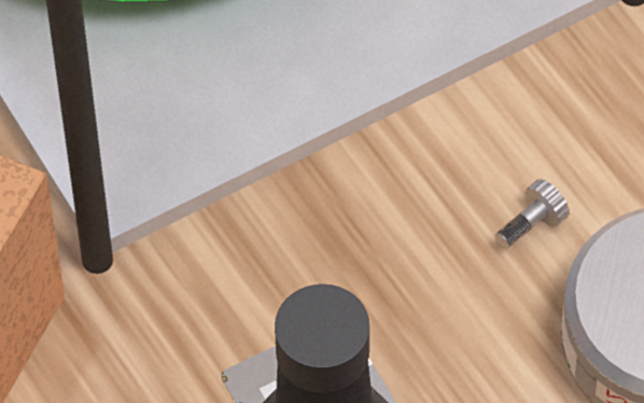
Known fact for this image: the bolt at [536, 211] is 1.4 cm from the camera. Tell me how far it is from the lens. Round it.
It looks closer to 1.4 meters, so I'd double-check that 1.4 cm.

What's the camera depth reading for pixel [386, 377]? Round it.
1.4 meters

